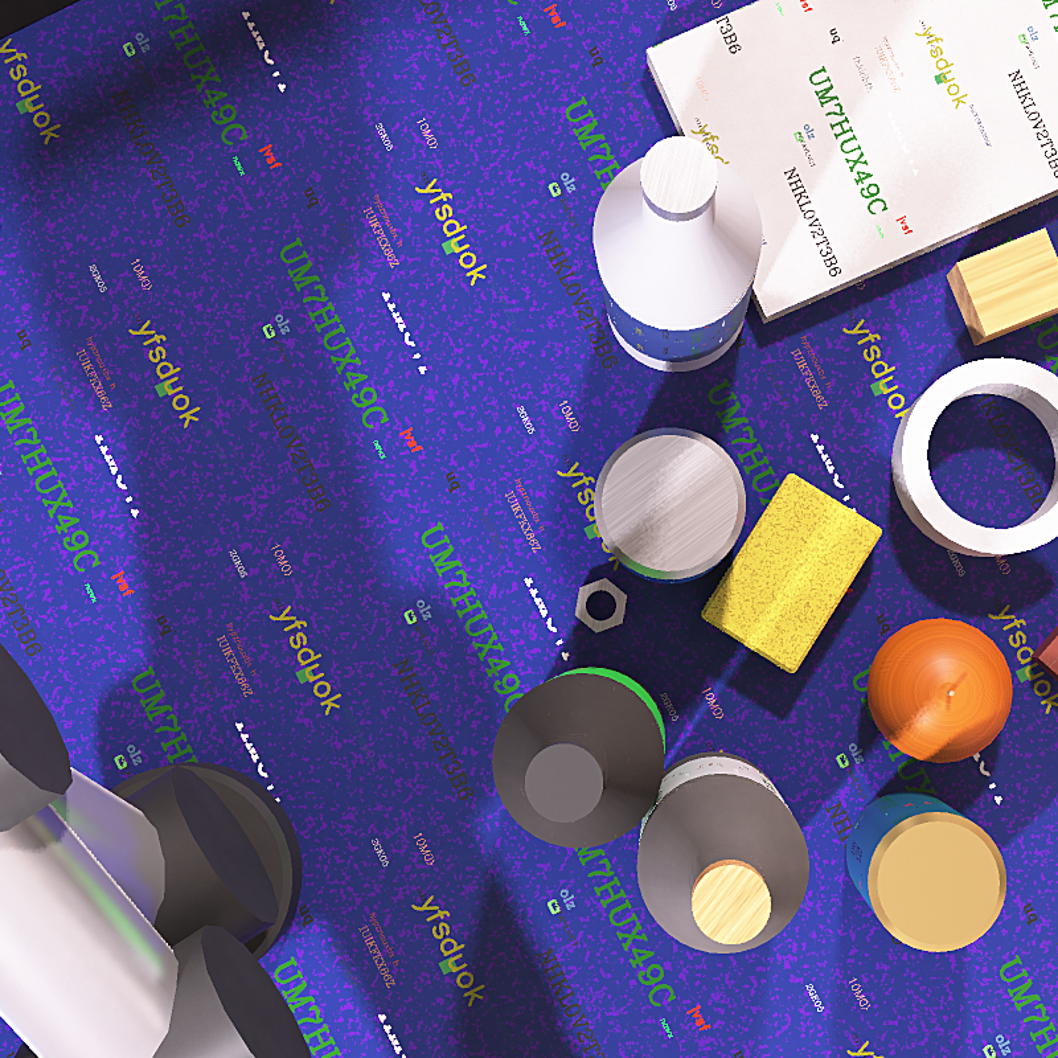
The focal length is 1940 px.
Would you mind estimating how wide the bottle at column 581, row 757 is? My estimate is 2.9 in.
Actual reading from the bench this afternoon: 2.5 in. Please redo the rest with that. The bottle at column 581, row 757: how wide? From what you told me, 2.5 in.
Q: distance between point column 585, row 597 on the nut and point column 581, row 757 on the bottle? I get 9.9 in.
